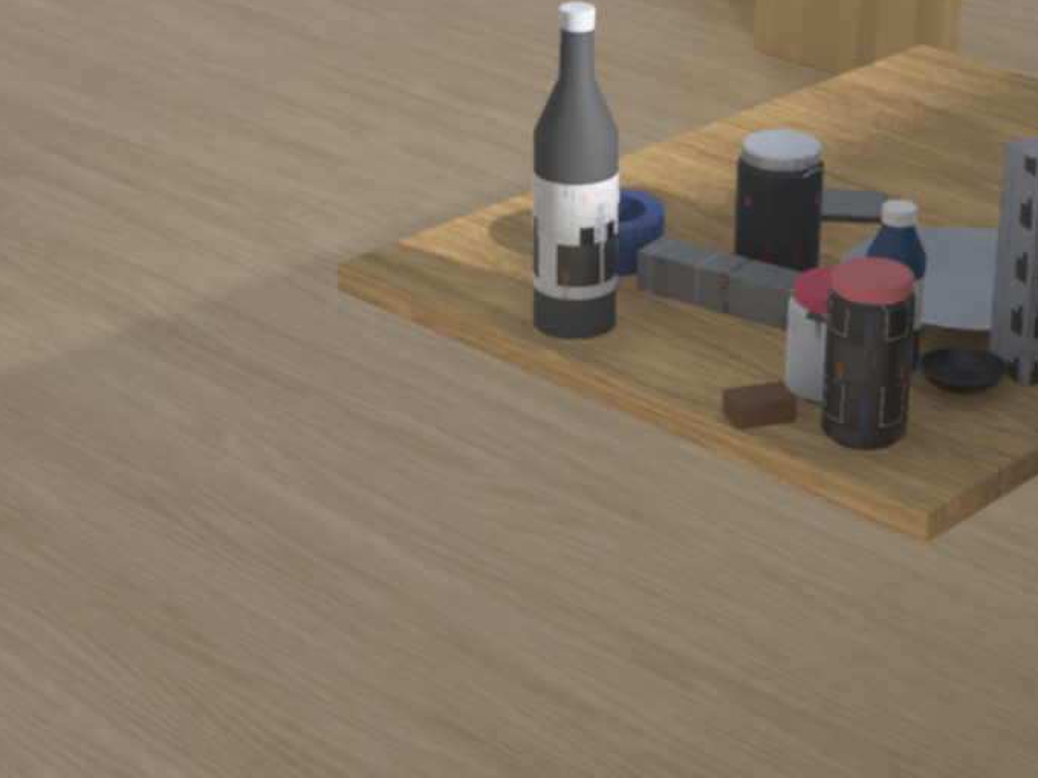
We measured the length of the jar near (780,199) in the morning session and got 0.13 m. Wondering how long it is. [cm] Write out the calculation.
Physical size = 13.0 cm, as given
Answer: 13.0 cm
